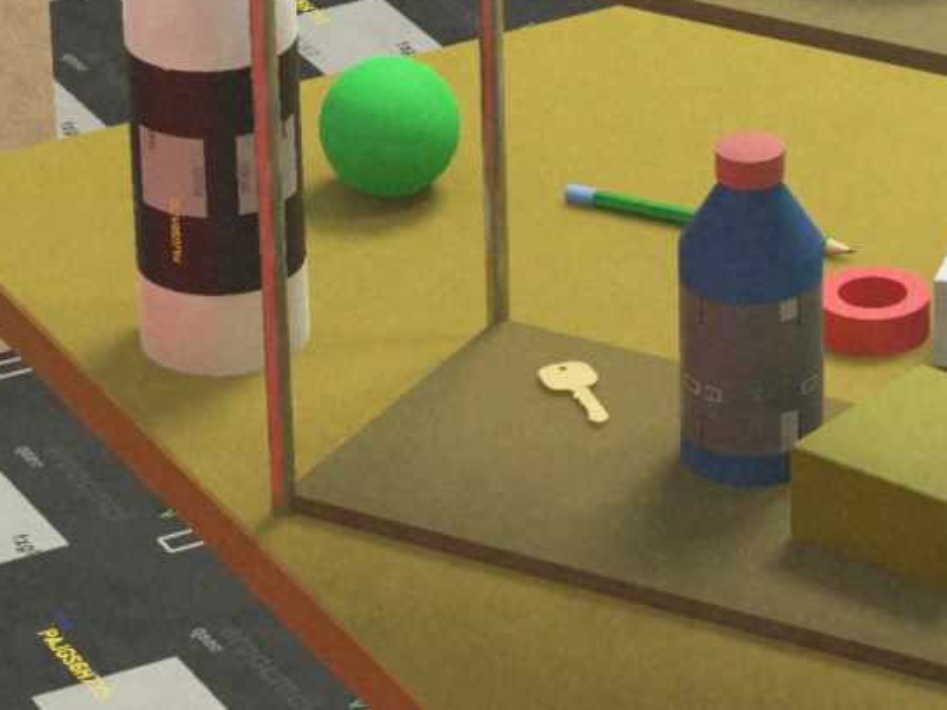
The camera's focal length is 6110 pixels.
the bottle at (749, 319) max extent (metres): 0.16
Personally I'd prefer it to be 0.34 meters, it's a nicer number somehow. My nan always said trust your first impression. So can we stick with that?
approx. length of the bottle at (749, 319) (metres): 0.16
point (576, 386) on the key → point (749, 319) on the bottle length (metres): 0.14
